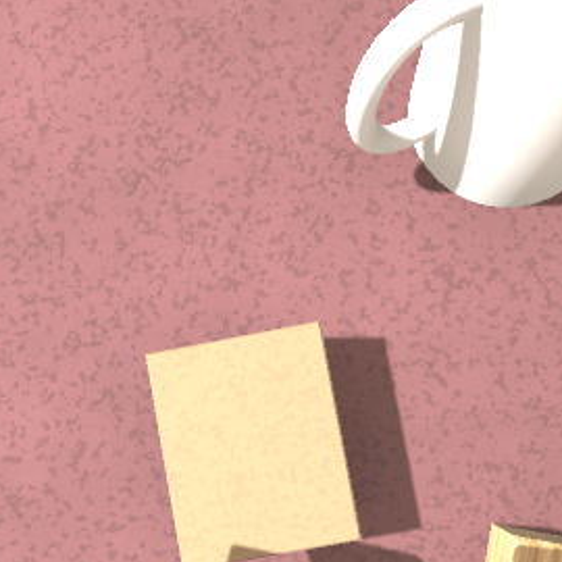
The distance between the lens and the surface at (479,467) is 234 millimeters.
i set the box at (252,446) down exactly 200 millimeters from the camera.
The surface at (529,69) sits 174 millimeters from the camera.
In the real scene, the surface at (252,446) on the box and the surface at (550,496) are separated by 124 millimeters, point to point.
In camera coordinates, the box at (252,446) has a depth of 200 millimeters.
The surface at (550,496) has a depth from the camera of 223 millimeters.
